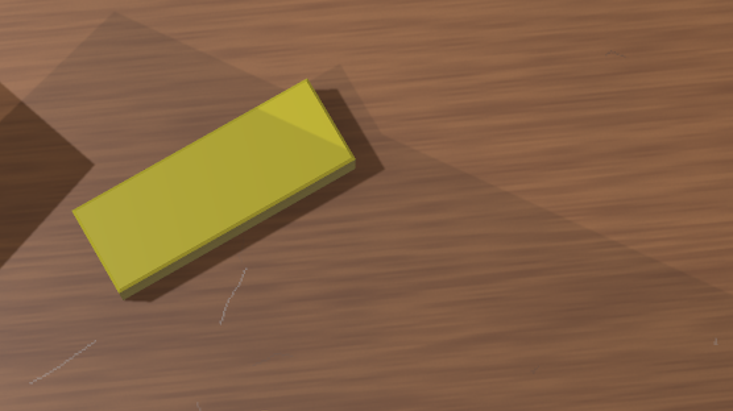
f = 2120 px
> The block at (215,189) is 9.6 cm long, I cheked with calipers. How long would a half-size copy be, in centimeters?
4.8 cm
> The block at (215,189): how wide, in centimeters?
About 3.6 cm
